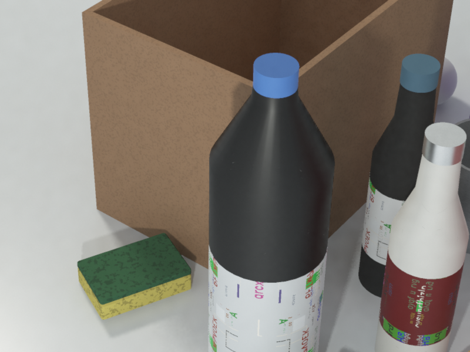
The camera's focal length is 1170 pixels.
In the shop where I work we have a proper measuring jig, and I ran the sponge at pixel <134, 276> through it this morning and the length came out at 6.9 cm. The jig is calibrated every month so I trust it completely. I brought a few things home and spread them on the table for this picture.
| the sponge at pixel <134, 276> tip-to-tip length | 6.9 cm. |
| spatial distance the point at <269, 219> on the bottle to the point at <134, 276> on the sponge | 19.6 cm. |
